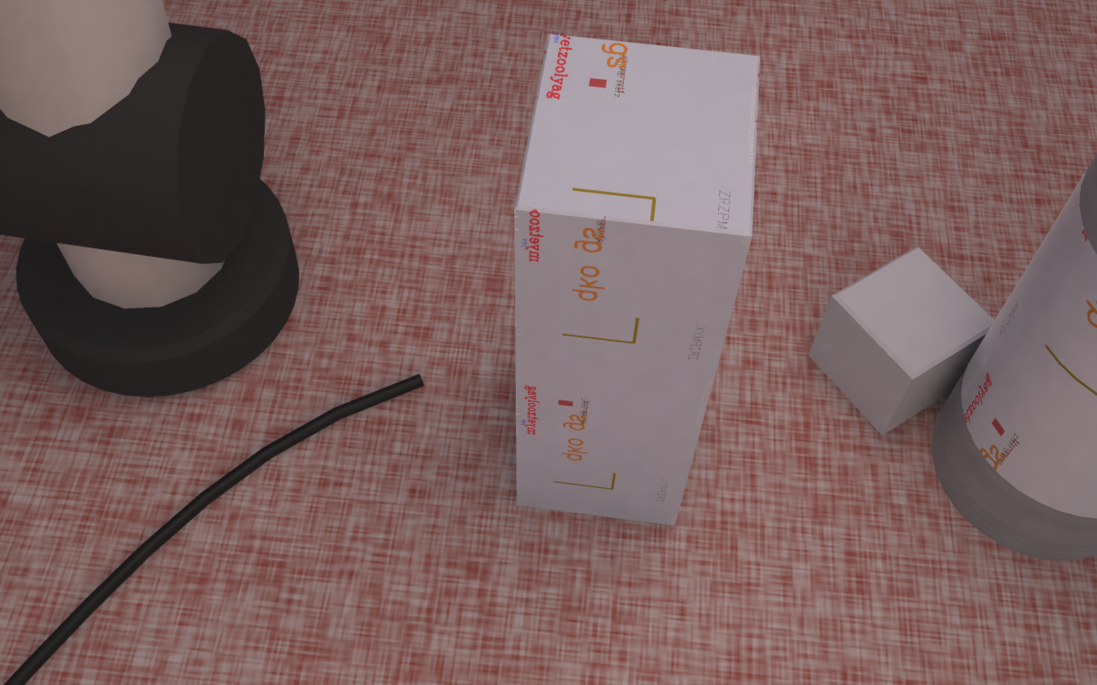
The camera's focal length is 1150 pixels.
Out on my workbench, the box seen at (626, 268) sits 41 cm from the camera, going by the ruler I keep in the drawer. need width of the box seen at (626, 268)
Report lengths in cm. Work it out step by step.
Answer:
Depth = 41.0 cm (as stated)
Edge pixels: (515, 269), (736, 292)
Size in pixels = √((736 - 515)² + (292 - 269)²) = 222 px
Physical size = depth × size in pixels / focal length = 41.0 × 222 / 1150 = 7.9 cm
